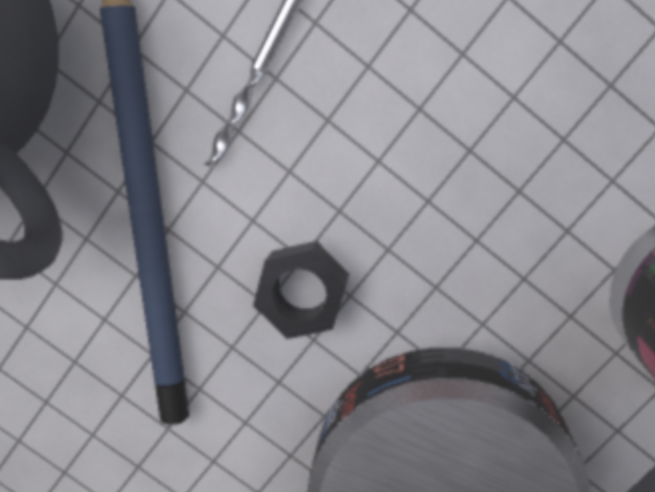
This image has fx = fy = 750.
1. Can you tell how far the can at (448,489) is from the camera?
around 212 mm
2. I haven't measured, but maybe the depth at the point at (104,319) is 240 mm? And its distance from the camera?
around 249 mm
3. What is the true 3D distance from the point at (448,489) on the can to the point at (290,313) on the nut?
around 71 mm
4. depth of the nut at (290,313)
around 234 mm
